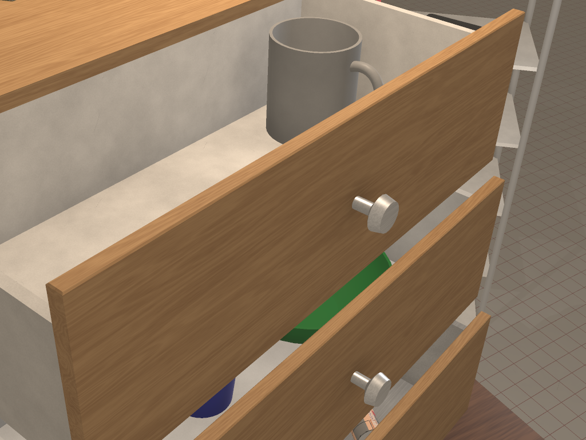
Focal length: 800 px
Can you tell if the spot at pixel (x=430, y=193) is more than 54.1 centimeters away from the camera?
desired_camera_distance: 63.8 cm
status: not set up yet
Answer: Yep
